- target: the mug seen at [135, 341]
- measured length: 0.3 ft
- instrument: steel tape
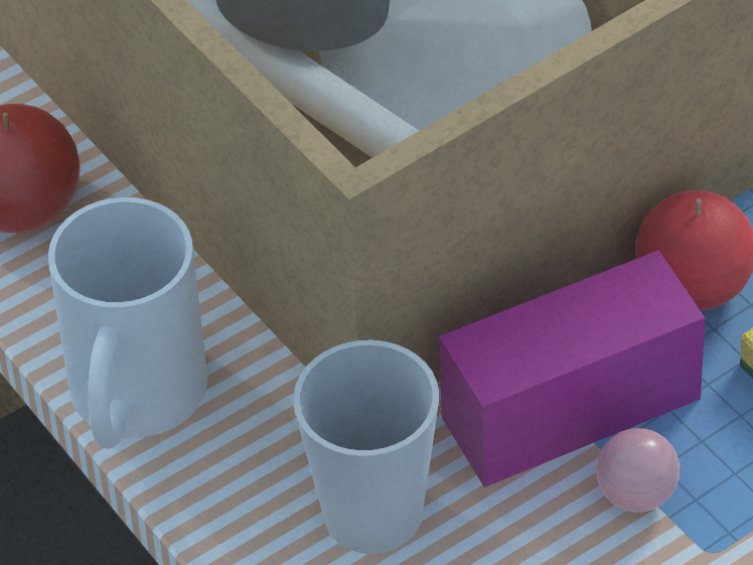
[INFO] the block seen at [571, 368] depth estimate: 4.3 ft
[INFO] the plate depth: 4.8 ft
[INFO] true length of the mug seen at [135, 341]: 0.3 ft
